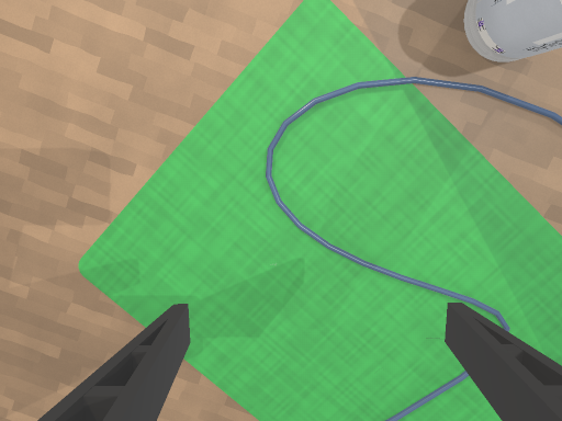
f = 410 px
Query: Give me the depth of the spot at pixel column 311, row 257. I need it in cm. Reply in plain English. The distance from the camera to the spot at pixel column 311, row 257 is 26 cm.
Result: That's 26 cm.
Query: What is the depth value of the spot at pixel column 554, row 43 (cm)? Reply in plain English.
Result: Depth: 18.1 cm.
